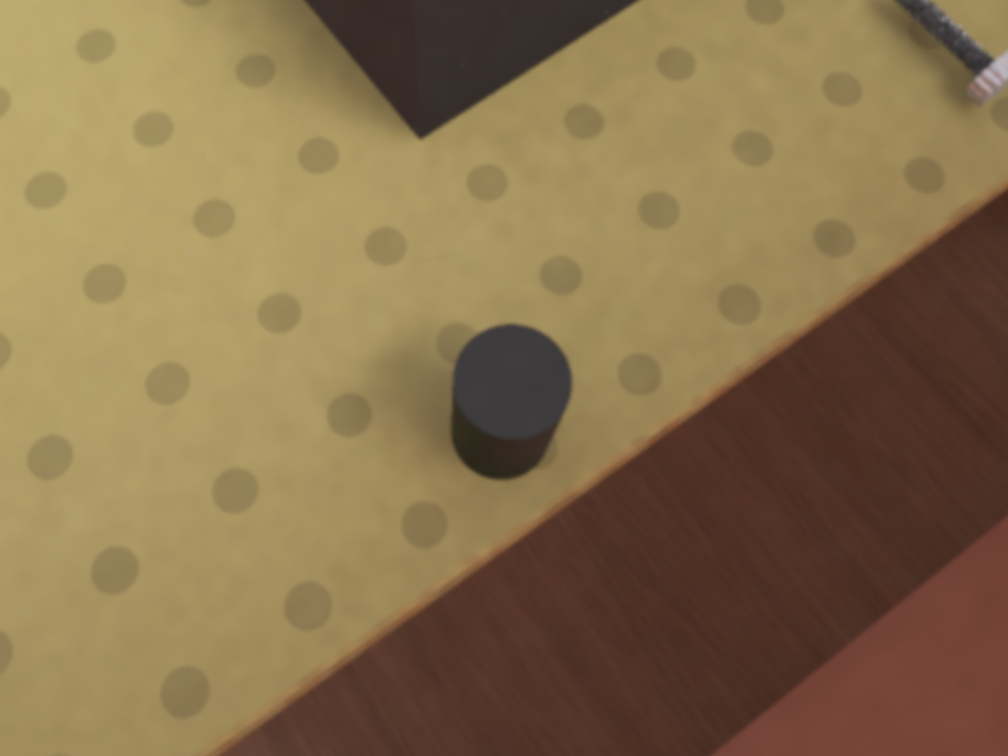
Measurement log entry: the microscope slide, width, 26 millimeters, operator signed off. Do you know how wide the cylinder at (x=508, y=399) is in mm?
About 28 millimeters.
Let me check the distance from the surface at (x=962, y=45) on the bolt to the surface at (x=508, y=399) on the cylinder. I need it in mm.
Looks like 206 millimeters.
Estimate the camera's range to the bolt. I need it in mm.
Roughly 325 millimeters.
